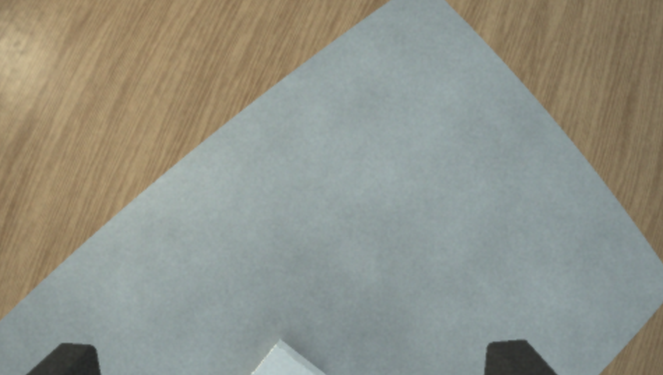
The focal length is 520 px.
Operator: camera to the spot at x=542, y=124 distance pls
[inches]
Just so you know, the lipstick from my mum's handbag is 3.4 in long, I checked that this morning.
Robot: ~14.6 in
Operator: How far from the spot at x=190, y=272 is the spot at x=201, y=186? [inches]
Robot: ~2.4 in
